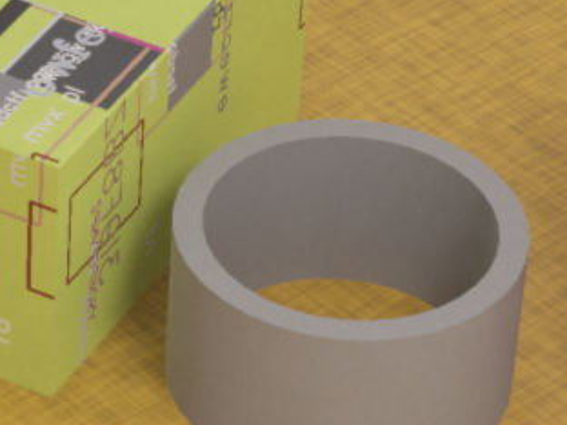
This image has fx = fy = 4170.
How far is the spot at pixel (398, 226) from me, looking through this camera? 110.8 cm
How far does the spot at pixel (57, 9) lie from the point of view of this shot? 108.2 cm
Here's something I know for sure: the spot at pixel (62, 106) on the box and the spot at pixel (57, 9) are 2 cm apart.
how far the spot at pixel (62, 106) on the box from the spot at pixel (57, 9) 2 cm
